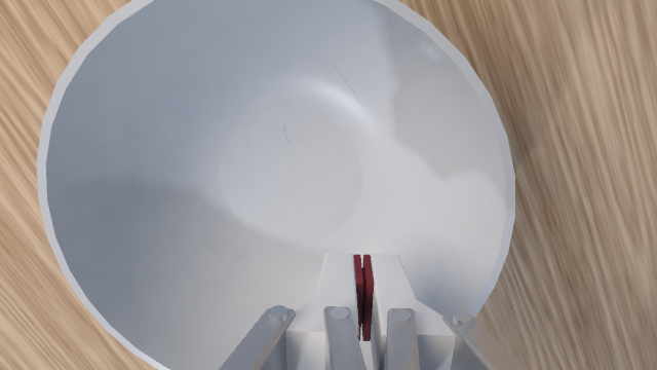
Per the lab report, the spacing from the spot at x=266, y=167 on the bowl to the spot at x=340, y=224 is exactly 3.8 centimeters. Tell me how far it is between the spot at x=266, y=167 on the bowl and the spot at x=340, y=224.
You said it's 3.8 centimeters.
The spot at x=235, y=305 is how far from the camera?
The depth is 17.2 centimeters.
